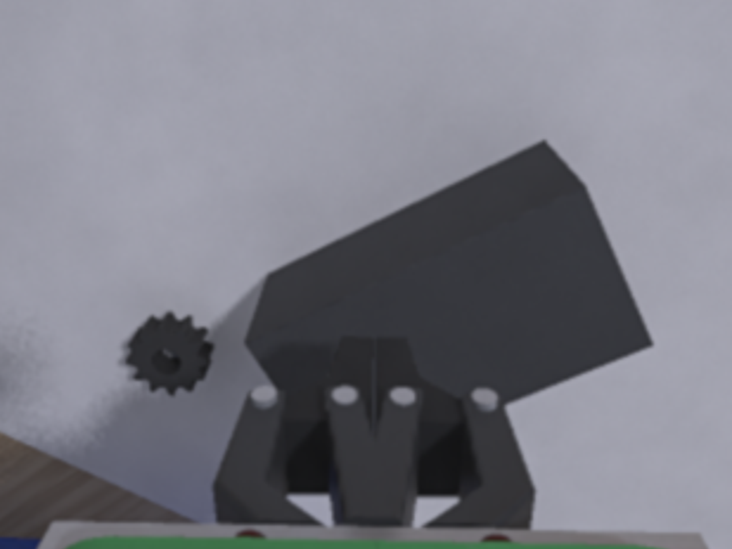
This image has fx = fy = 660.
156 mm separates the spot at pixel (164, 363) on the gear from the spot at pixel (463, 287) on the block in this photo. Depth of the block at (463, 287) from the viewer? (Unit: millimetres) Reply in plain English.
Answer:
The depth is 231 mm.
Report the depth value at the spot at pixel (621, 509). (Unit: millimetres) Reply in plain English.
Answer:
The depth is 356 mm.
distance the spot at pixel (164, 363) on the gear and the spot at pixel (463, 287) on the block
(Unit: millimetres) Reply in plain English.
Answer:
156 mm
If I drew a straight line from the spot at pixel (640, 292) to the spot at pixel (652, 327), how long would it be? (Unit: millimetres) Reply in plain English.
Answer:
Straight line: 20 mm.
